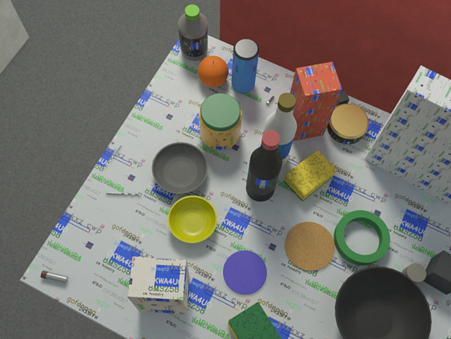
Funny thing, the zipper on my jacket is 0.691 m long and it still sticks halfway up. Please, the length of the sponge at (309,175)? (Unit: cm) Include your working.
Depth ≈ 110.4 cm
Edge pixels: (291, 189), (328, 160)
Span in the image = √((328 − 291)² + (189 − 160)²) = 47 px
Focal length ≈ 540 px
Actual span = depth × span in the image / focal length = 110.4 × 47 / 540 = 9.6 cm
